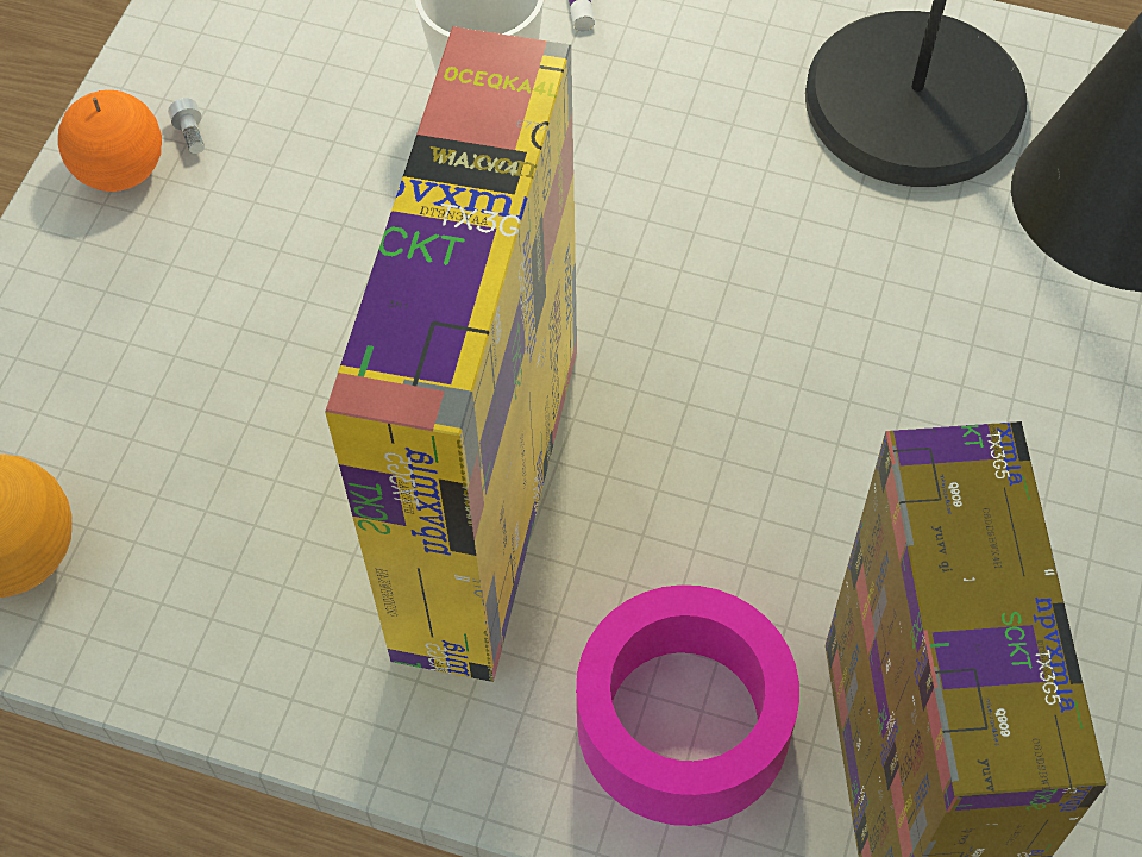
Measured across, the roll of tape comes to 4.2 inches.
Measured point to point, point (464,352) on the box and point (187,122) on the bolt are 17.9 inches apart.
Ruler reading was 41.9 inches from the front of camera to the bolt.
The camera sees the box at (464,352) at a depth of 27.4 inches.
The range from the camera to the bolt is 41.9 inches.
